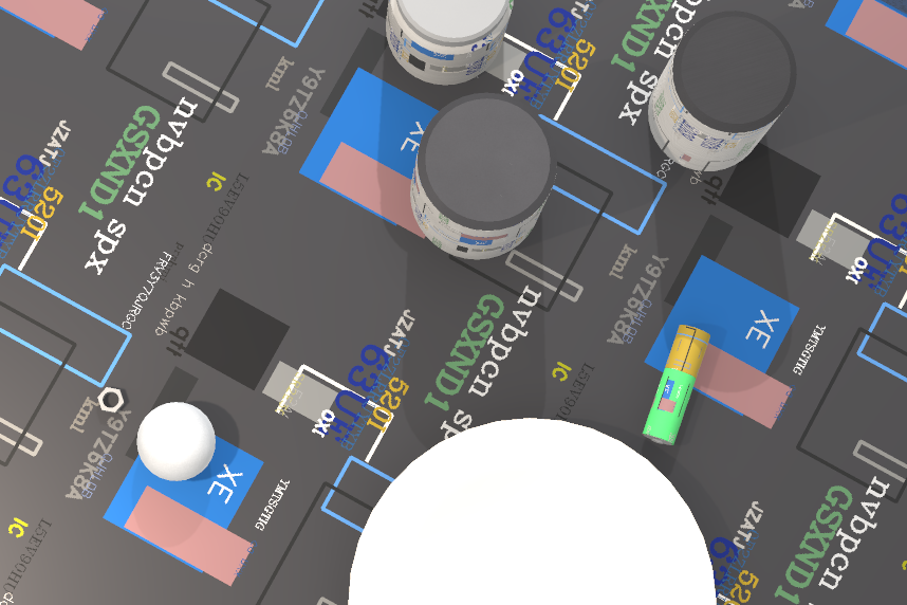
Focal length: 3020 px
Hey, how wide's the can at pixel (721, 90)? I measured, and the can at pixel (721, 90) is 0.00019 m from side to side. 0.00019 m can't be right. It looks like about 0.06 m.
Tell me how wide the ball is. 0.04 m.
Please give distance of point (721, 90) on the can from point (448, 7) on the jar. 0.15 m.
